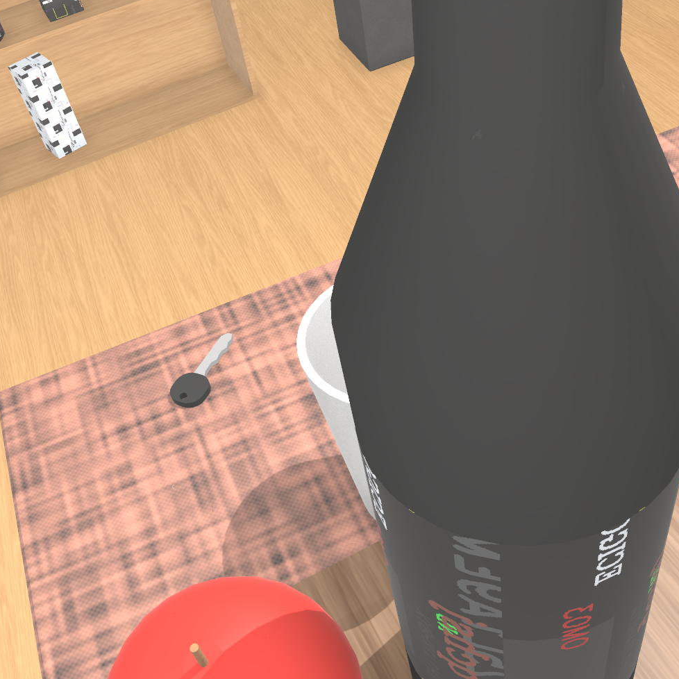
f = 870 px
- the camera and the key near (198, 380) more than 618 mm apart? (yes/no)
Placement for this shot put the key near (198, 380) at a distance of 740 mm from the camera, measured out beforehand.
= yes
